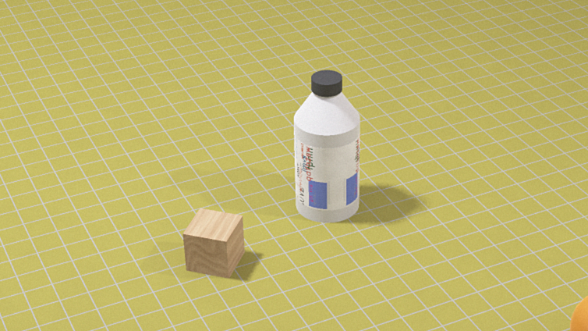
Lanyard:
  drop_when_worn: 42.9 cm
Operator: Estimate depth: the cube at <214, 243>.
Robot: 106.5 cm
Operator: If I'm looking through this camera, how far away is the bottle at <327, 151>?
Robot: 110.9 cm
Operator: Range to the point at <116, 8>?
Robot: 158.4 cm
